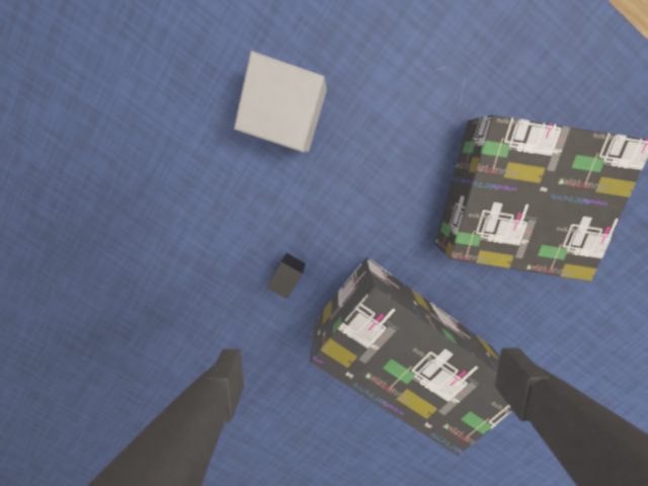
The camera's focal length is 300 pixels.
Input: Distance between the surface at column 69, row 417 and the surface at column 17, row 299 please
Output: 0.142m or so.
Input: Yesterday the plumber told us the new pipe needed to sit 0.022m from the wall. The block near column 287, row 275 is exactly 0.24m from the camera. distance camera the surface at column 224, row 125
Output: It's 0.232m away.
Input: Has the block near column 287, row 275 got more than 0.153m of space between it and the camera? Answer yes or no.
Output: Yes.
